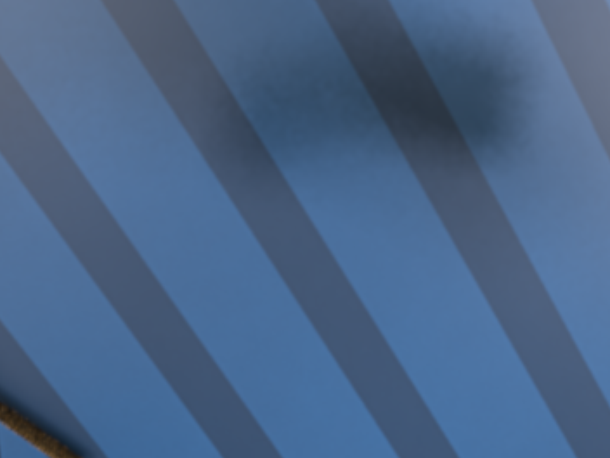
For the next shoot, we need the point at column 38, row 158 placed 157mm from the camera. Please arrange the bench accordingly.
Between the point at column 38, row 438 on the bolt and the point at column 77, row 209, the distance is 38mm.
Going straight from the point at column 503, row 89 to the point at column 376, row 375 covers 48mm.
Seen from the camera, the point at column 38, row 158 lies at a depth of 147mm.
